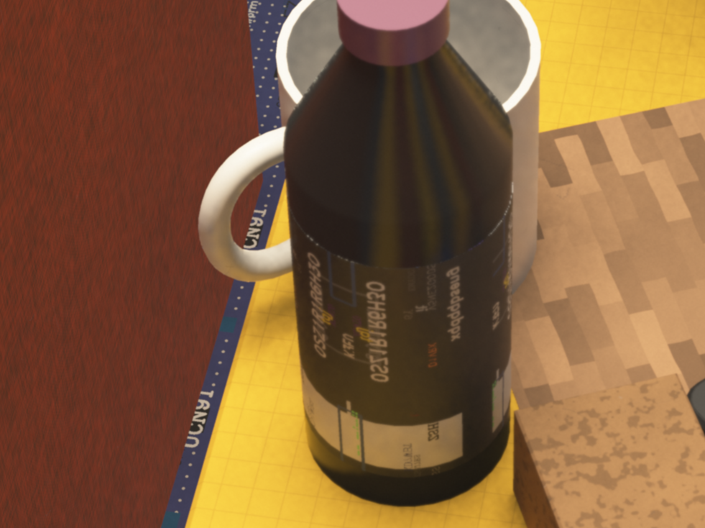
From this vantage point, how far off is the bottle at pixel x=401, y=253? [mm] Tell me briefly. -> 754 mm from the camera.
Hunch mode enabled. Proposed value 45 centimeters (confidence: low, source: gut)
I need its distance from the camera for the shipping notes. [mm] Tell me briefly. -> 754 mm.
